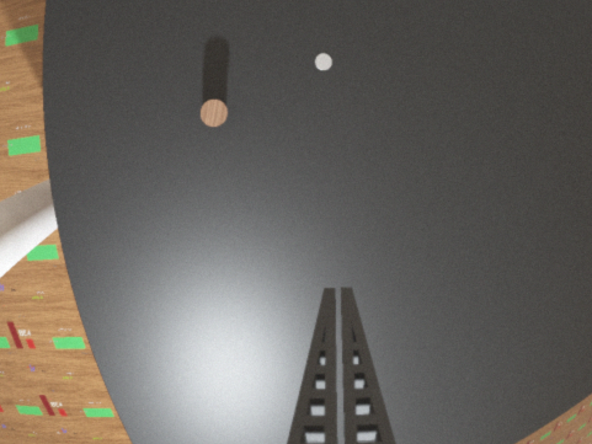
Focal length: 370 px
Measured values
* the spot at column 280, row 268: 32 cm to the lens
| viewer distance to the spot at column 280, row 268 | 32 cm |
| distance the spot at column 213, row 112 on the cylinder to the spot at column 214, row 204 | 8.1 cm |
